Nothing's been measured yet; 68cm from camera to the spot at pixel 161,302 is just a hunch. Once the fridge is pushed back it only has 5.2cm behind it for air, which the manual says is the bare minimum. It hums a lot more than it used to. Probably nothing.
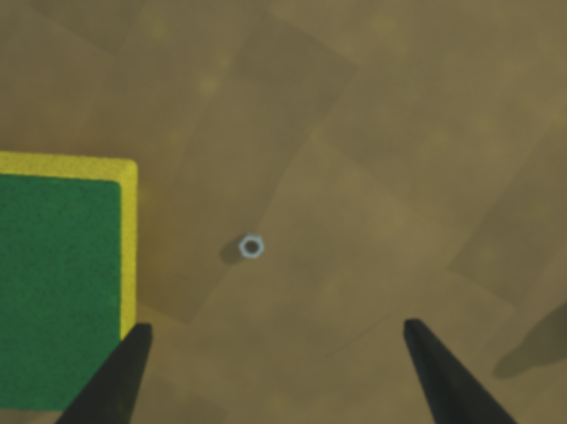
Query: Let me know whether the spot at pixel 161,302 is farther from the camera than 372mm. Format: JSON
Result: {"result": false}
